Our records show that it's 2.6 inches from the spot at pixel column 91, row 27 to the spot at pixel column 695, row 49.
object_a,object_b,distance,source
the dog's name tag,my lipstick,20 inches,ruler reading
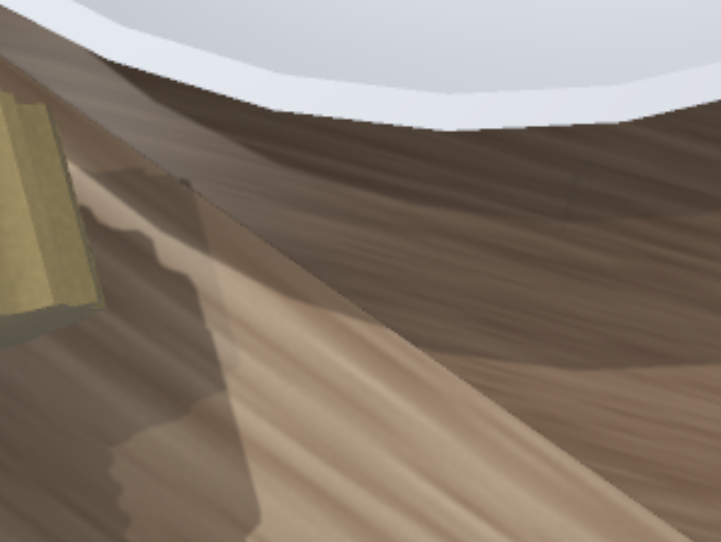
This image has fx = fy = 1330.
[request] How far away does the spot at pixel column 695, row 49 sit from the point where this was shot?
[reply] About 5.7 inches.
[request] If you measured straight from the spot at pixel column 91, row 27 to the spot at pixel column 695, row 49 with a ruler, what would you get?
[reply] 2.6 inches.
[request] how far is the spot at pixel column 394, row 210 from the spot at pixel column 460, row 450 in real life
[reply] About 1.3 inches.
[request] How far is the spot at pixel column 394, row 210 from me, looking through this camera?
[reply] About 7.2 inches.
